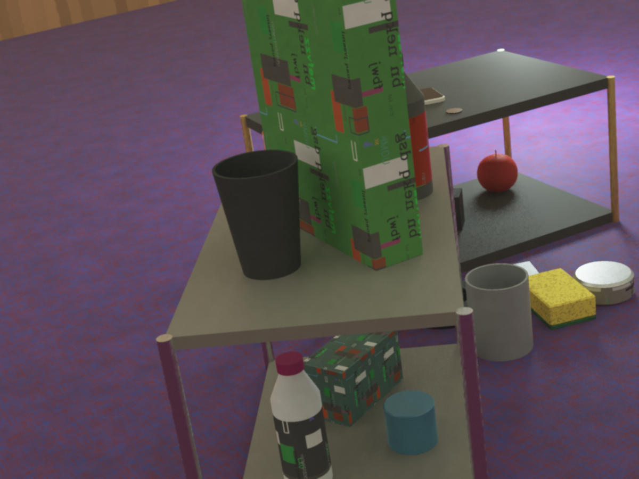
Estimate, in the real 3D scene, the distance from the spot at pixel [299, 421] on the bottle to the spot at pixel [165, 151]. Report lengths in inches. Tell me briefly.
It's about 57.9 in.
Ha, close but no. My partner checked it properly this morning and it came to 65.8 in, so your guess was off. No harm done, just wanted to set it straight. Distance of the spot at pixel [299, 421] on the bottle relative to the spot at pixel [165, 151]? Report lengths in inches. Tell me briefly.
It comes to 65.8 in.
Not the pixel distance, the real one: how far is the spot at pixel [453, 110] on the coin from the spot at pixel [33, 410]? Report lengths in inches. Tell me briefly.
I get 33.7 in.
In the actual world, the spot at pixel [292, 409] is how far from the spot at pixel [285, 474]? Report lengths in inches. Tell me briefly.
I get 4.2 in.
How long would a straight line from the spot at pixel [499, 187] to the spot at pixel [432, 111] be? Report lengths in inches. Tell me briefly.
14 in
